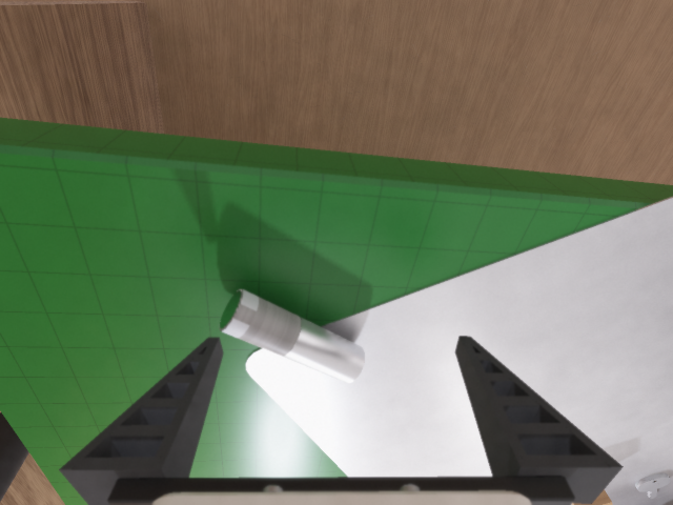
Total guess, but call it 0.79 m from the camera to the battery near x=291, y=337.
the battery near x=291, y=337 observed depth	0.146 m.
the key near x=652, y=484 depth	0.318 m.
